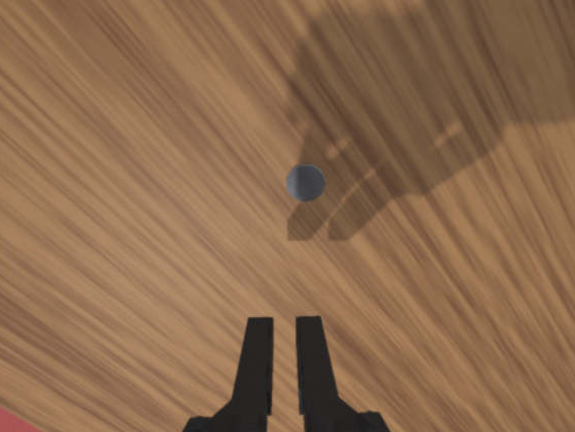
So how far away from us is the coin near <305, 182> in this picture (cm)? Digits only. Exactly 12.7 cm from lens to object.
12.7
